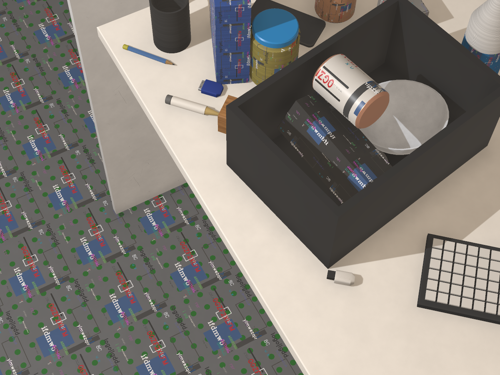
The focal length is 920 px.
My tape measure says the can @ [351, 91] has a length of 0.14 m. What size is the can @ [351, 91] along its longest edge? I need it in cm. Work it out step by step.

Actual size = 14.0 cm (your figure)
There's nothing to calculate: the length is 14.0 cm.
